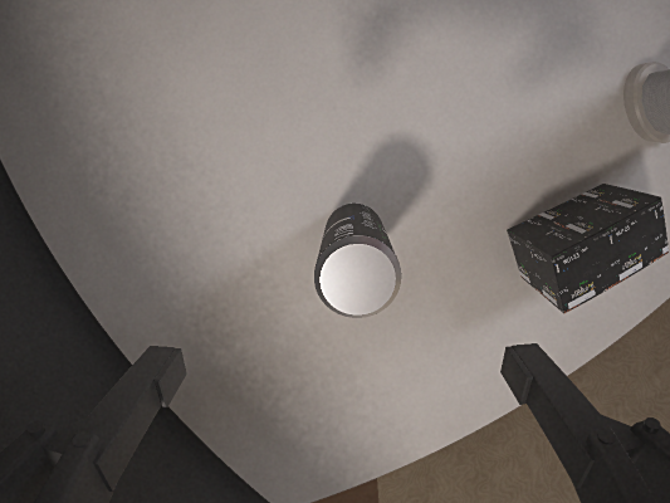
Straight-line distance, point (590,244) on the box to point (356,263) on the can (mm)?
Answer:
191
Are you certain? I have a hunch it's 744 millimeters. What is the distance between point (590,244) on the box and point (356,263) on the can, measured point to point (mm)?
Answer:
191
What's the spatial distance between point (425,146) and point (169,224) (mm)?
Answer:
257
